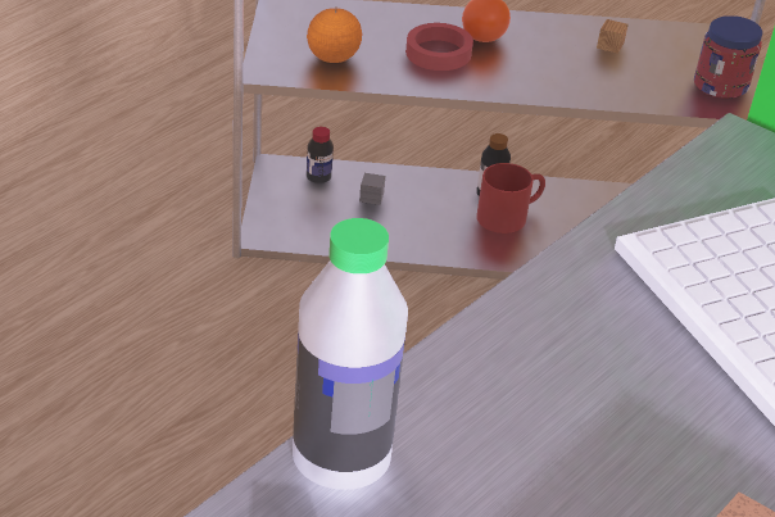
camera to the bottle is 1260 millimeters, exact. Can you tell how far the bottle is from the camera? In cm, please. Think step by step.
Distance ~ 126.0 cm (as stated)
Answer: 126.0 cm
